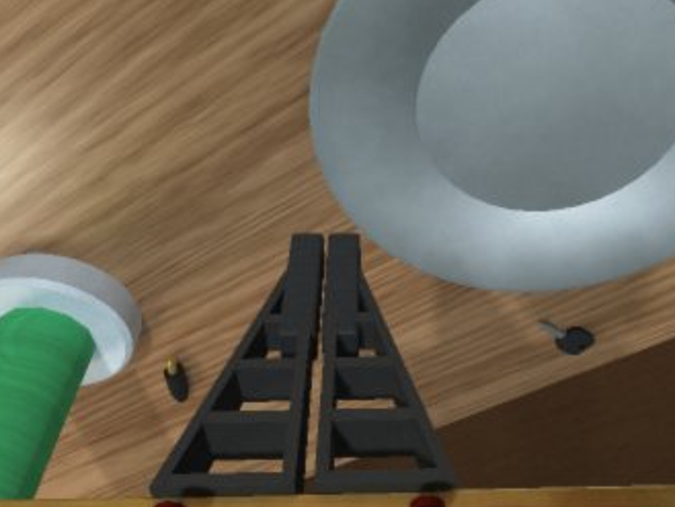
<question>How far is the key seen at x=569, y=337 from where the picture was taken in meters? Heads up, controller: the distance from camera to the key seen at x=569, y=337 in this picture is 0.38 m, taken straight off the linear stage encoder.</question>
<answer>0.38 m</answer>
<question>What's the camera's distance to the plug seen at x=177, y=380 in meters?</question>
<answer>0.409 m</answer>
